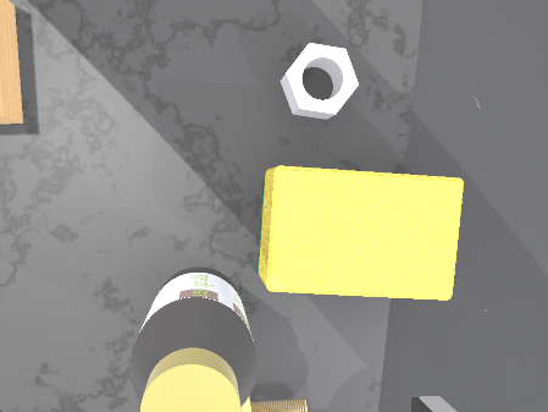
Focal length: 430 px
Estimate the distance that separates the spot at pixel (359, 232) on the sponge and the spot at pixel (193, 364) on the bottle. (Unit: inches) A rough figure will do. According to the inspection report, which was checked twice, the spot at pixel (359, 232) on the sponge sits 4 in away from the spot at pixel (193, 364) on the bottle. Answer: 4
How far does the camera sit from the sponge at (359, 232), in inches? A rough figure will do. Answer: 8
